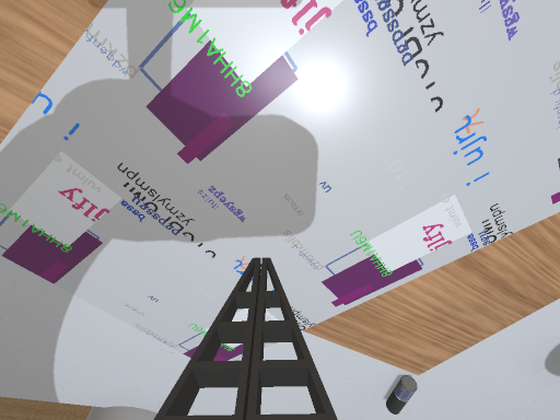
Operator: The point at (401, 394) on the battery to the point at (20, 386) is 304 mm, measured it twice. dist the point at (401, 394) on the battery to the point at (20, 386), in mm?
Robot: 304 mm, going by the figure you gave.
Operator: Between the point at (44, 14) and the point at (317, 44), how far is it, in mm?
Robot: 87 mm
